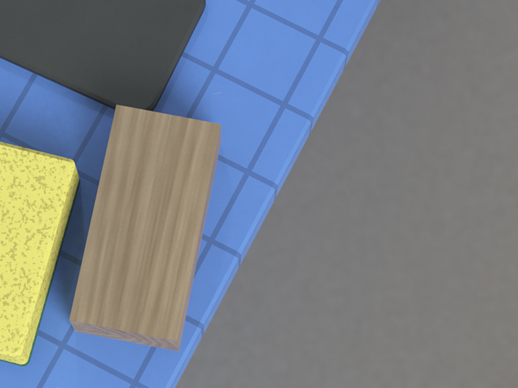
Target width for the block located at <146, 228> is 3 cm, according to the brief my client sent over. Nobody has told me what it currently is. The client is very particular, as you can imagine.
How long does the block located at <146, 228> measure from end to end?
11 cm end to end.
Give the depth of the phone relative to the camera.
Roughly 82 cm.
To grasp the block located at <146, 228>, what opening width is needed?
roughly 5 cm
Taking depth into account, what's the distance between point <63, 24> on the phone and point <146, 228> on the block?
12 cm or so.
